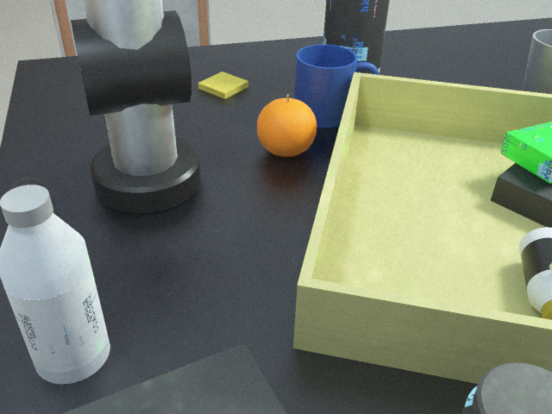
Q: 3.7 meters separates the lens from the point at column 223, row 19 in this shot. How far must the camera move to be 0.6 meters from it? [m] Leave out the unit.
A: 3.1
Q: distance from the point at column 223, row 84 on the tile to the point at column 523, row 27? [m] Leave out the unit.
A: 0.648
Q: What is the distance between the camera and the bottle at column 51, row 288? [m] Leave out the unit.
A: 0.382
